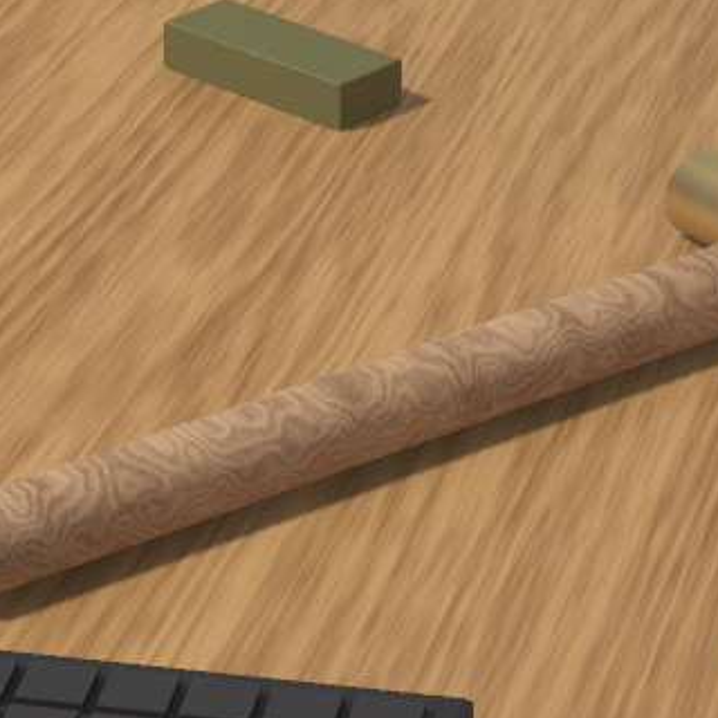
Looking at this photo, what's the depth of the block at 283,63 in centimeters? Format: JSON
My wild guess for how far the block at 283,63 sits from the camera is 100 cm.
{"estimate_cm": 116.3}
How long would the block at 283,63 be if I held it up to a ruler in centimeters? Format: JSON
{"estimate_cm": 8.4}
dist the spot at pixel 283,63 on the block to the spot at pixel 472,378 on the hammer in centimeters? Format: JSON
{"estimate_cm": 23}
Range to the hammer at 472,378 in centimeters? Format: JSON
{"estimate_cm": 96.4}
